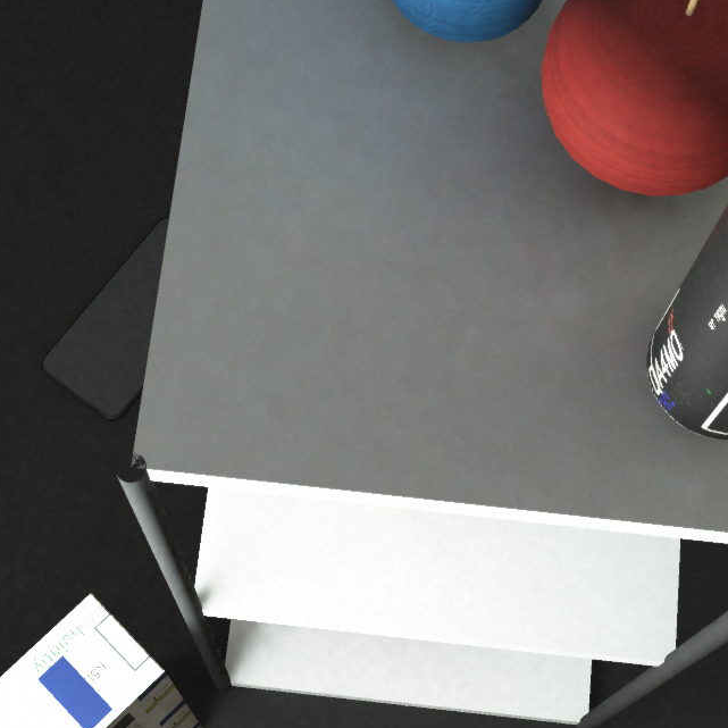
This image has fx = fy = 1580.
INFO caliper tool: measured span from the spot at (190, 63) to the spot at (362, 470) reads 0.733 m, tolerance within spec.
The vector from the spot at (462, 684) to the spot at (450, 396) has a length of 0.538 m.
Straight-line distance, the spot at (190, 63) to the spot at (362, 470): 0.733 m.
